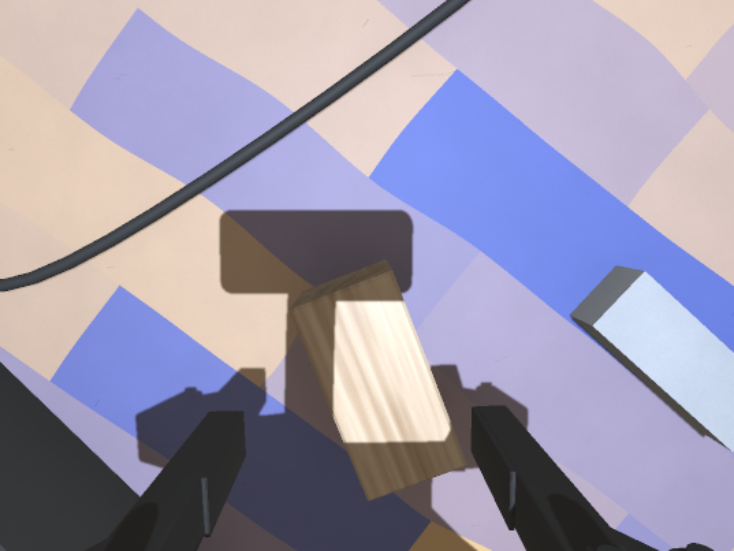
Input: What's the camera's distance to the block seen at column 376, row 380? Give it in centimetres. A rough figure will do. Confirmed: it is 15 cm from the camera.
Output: 15 cm
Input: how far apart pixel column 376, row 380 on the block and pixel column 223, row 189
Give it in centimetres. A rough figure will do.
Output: approximately 10 cm
